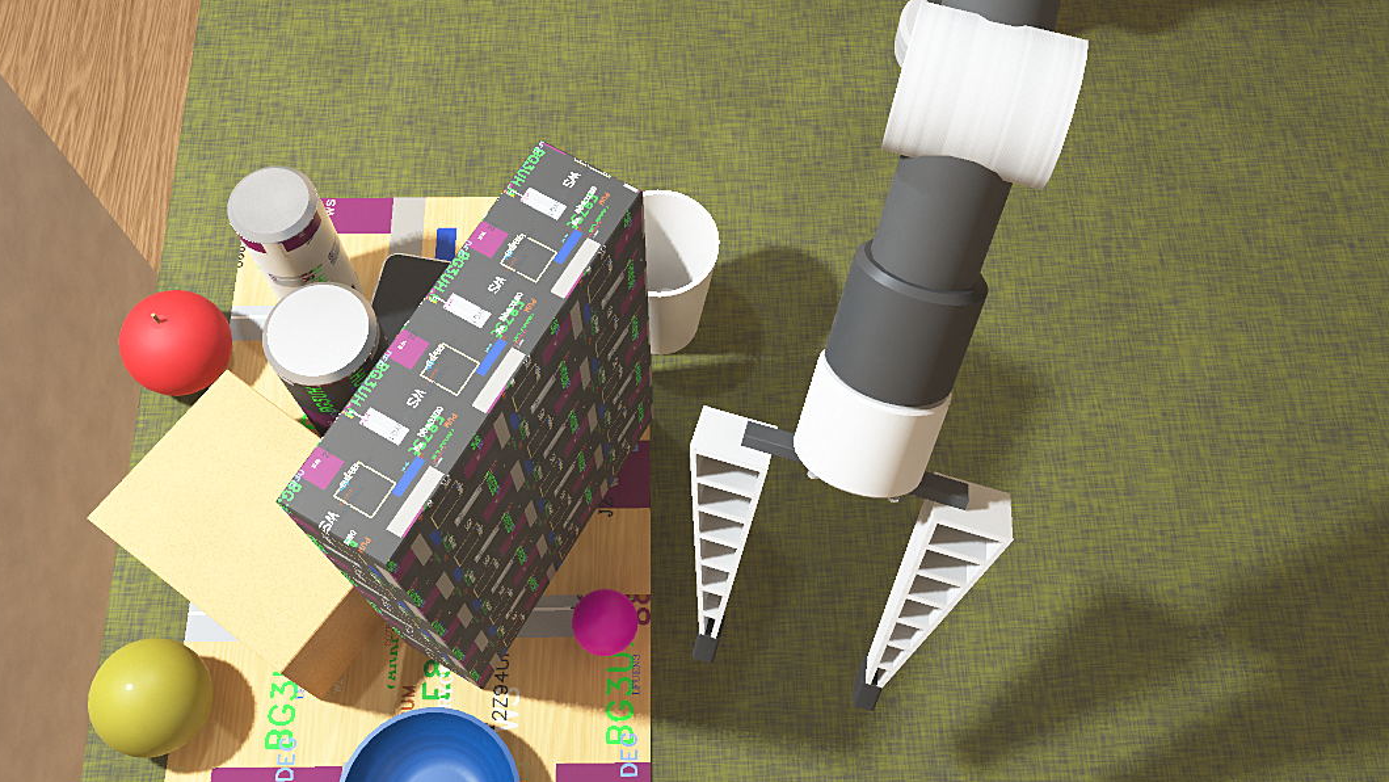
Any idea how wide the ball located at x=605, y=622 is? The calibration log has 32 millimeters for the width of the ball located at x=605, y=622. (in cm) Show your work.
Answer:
Actual size = 3.2 cm, as given
There's nothing to calculate: the width is 3.2 cm.
